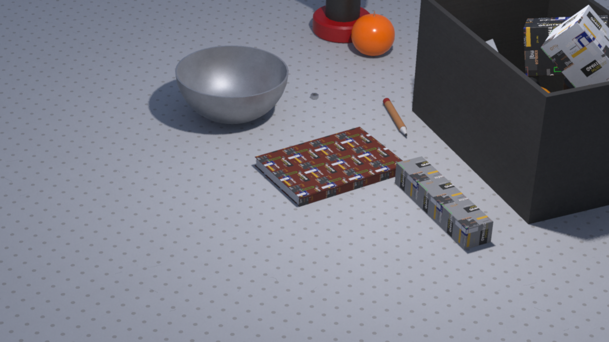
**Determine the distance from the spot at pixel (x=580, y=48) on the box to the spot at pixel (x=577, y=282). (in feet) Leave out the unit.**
1.2

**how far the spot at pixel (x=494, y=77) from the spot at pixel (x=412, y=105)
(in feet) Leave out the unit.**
1

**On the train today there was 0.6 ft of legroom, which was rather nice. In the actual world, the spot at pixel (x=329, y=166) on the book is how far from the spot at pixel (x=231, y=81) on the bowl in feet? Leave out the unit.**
1

